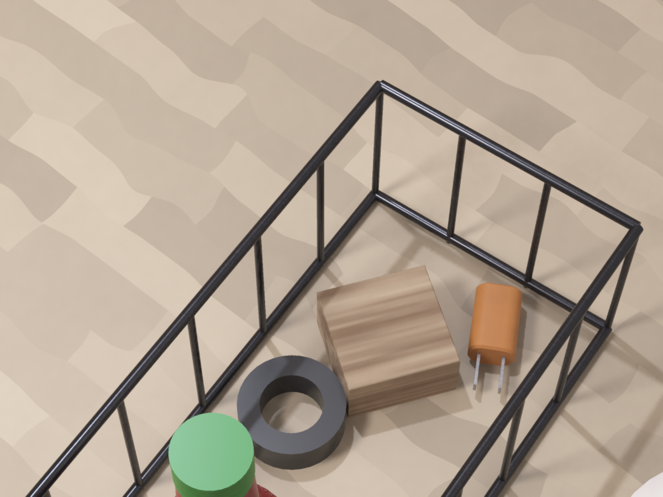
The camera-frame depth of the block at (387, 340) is 83.5 centimetres.
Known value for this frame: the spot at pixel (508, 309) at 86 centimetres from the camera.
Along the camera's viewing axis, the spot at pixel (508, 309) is 86 centimetres out.
